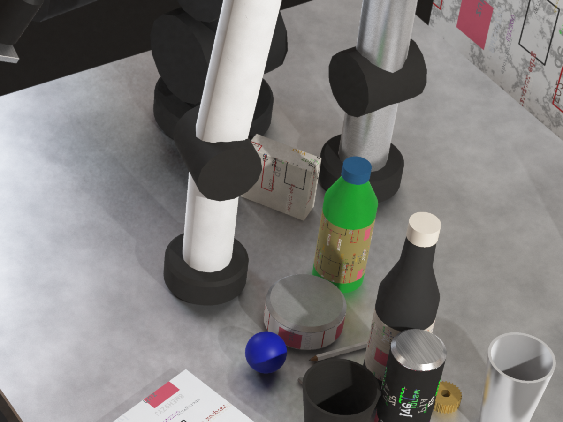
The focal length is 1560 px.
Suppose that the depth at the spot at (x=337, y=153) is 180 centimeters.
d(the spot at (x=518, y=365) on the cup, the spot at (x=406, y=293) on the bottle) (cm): 16
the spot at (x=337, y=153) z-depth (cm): 180
